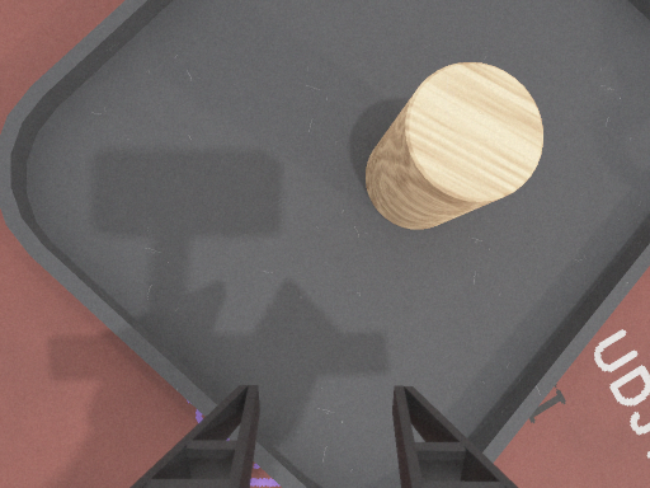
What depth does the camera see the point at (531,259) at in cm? It's roughly 24.1 cm from the lens.
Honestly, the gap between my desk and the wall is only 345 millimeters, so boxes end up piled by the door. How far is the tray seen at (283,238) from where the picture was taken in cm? It's 23 cm away.
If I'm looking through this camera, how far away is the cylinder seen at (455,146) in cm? About 16.8 cm.
